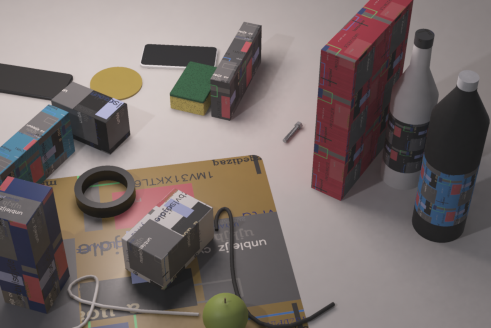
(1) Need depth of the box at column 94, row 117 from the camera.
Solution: About 1.63 metres from the camera.
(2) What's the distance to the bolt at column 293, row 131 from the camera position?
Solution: Somewhere near 1.72 metres.
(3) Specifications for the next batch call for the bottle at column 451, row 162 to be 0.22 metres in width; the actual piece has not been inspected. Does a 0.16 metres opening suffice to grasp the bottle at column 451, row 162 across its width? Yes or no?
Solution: Yes.
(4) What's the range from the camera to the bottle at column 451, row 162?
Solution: About 1.42 metres from the camera.
